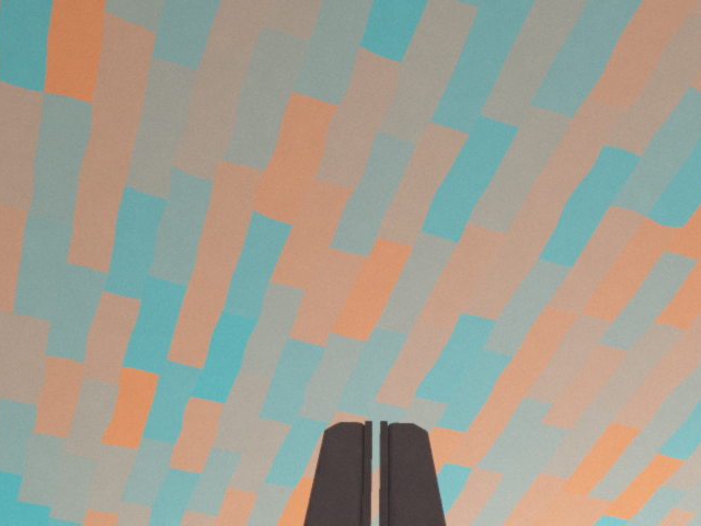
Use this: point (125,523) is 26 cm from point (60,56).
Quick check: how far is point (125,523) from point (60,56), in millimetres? 260mm.
